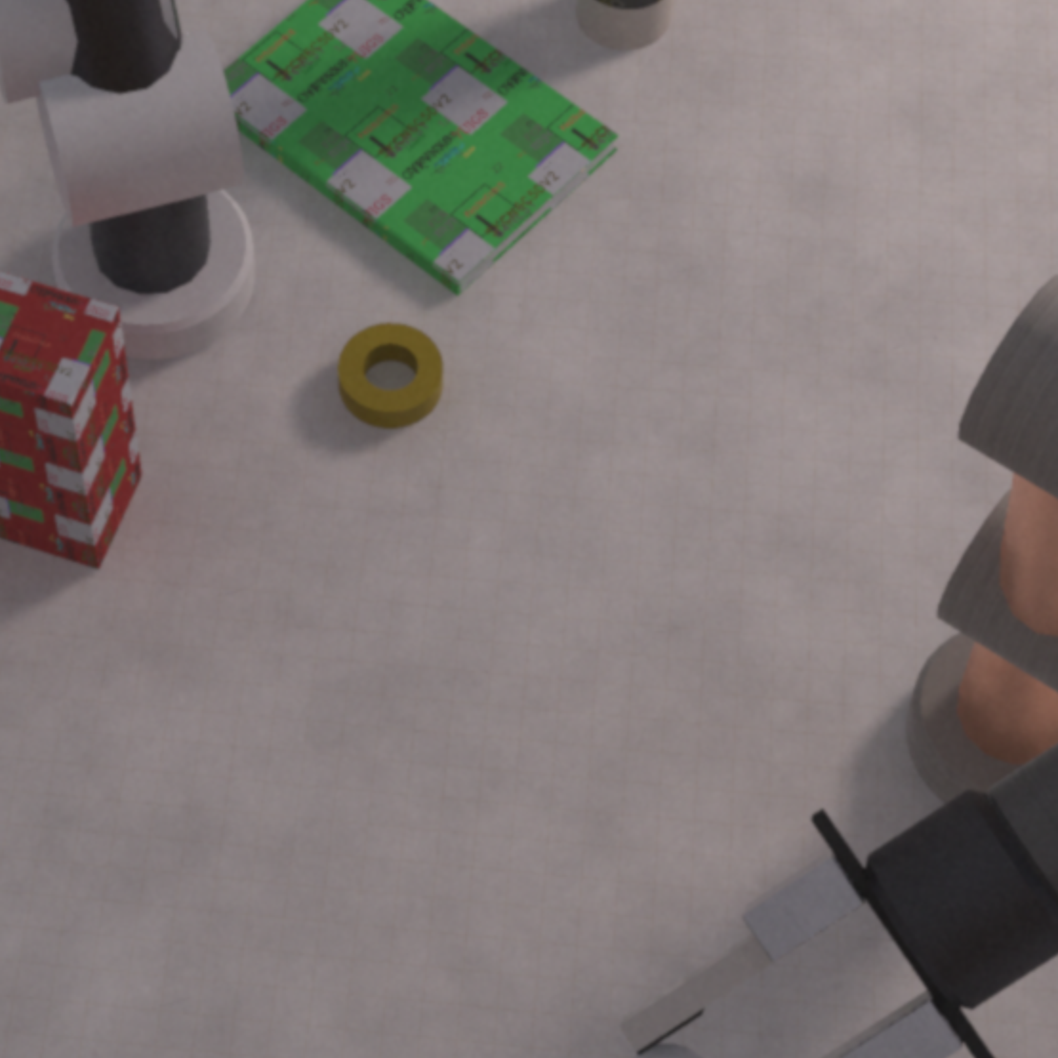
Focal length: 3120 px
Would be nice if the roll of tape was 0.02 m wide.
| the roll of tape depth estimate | 1.82 m. |
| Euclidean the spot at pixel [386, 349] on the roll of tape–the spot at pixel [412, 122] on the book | 0.16 m. |
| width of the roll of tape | 0.06 m. |
